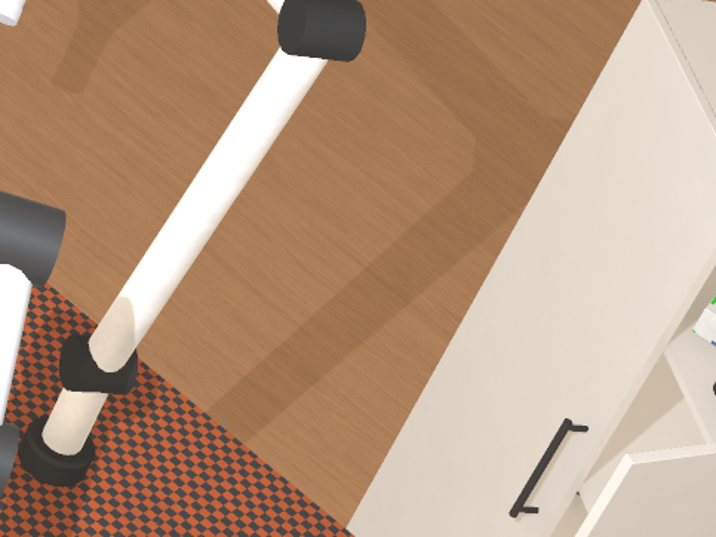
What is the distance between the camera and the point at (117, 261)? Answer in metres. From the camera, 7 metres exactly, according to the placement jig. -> 7
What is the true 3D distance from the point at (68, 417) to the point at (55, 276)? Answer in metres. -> 1.9
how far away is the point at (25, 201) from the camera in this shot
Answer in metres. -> 4.1
